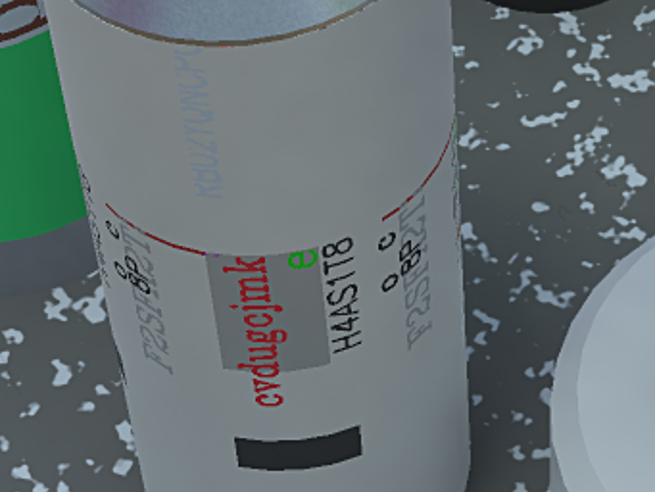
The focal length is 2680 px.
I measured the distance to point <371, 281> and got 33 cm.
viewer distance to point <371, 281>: 33 cm.
